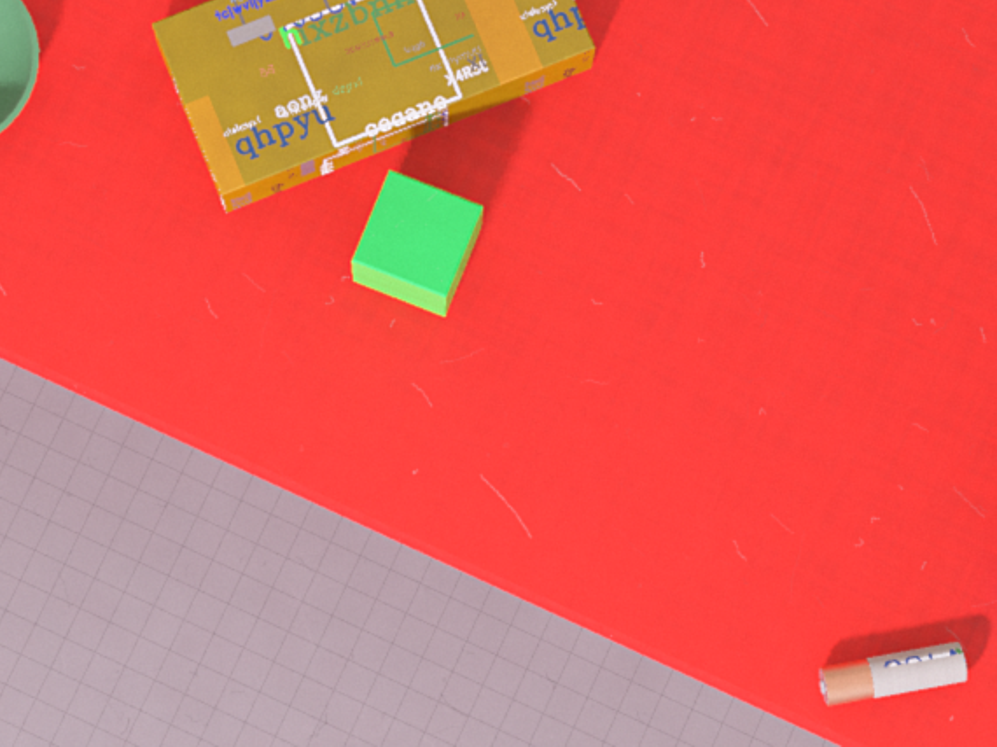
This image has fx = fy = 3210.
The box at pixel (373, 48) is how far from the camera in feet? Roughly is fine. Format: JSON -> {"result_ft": 5}
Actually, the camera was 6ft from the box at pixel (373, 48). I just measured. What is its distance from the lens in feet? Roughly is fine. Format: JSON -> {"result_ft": 6}
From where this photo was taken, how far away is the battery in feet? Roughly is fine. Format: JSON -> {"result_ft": 6}
